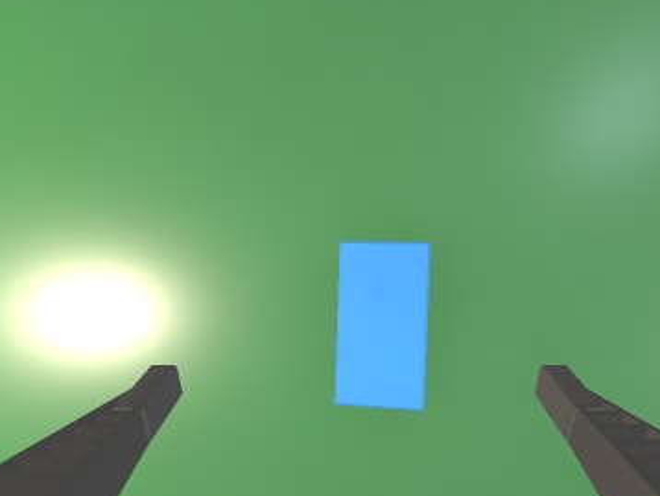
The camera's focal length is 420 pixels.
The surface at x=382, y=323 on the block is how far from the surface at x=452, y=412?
6.6 cm.
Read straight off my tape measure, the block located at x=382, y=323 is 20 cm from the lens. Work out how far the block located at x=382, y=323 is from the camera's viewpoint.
20 cm.
